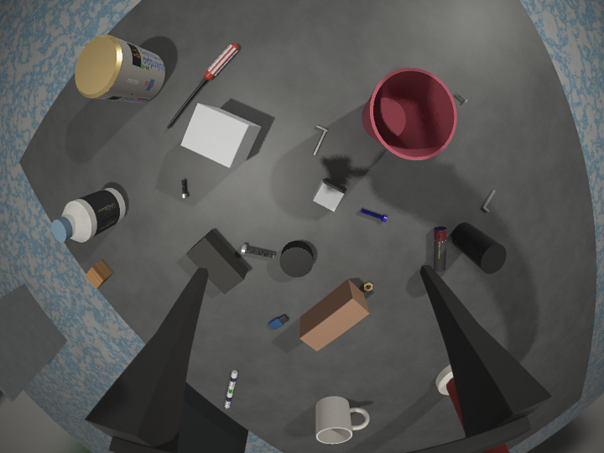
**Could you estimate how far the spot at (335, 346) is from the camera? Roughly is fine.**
45 cm

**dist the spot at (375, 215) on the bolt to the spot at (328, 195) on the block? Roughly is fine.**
7 cm

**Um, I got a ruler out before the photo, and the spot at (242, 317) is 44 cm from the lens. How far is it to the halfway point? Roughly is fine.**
22 cm

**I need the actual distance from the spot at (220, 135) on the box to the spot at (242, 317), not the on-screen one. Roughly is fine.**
29 cm

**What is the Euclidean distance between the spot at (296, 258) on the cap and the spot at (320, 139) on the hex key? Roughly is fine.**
16 cm

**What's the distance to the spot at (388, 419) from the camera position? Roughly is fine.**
53 cm

